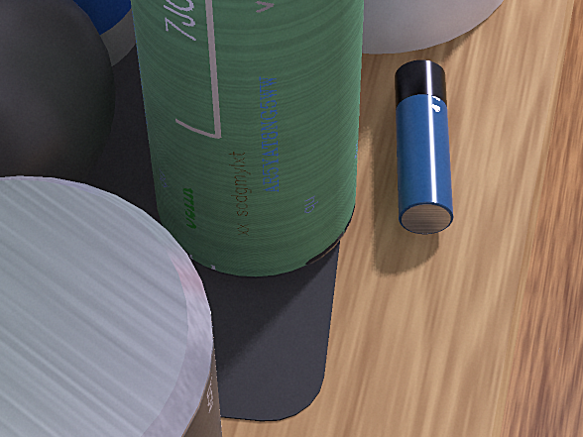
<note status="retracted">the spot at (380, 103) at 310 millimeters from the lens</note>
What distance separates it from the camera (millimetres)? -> about 439 millimeters
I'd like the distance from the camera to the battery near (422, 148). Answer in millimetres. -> about 411 millimeters
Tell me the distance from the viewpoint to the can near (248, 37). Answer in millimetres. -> about 325 millimeters
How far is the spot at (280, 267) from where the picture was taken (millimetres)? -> about 396 millimeters
